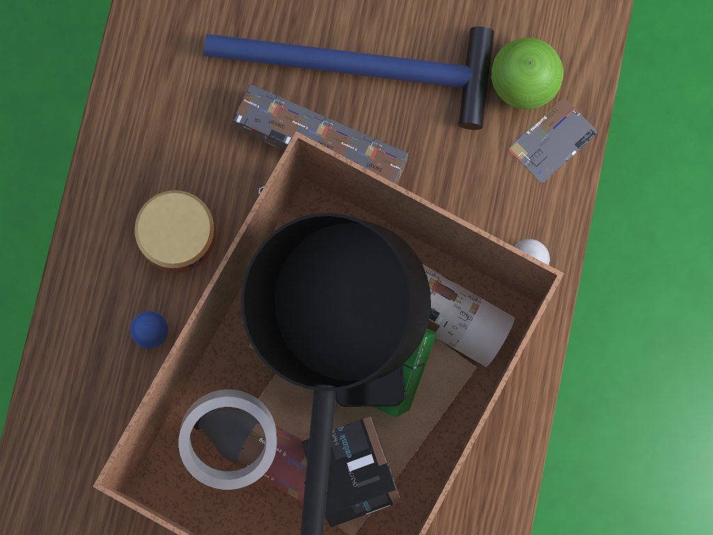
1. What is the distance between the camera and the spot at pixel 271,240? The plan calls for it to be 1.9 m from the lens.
Somewhere near 1.61 m.
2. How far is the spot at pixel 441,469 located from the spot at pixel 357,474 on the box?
About 0.16 m apart.
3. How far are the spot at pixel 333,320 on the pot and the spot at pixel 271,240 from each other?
approx 0.12 m
